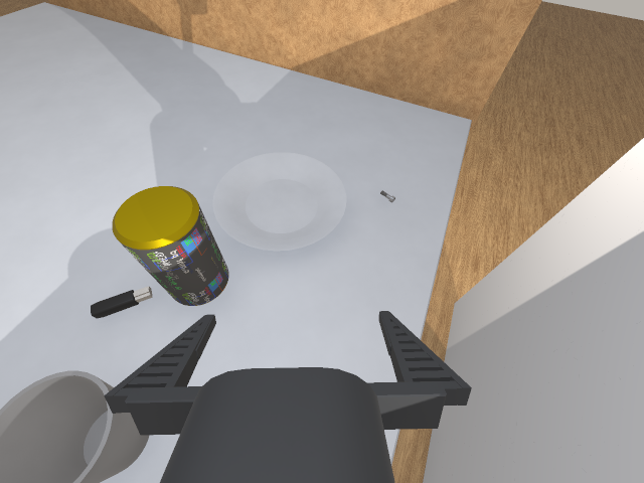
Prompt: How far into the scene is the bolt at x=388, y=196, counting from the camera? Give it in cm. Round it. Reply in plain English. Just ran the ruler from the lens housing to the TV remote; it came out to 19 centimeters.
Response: 41 centimeters, roughly.

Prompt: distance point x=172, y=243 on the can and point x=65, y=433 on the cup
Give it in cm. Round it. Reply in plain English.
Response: Around 17 centimeters, point to point.

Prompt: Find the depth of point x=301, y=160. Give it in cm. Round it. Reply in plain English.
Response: Around 43 centimeters.

